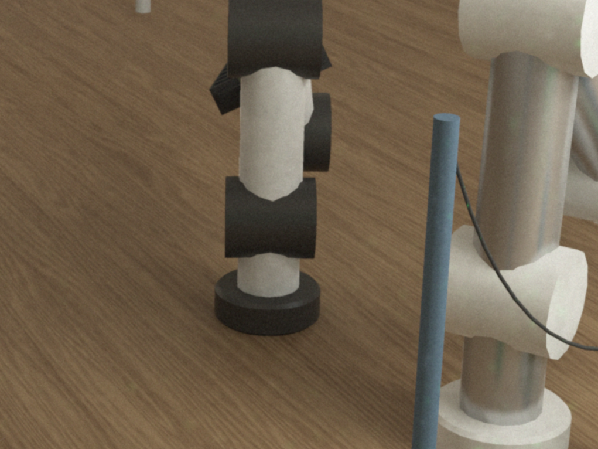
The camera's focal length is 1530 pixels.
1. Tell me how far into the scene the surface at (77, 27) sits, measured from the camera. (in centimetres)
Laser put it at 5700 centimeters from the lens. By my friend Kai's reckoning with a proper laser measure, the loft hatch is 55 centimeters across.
I think there's been a mix-up: it looks like 271.9 centimeters, not 5700 centimeters.
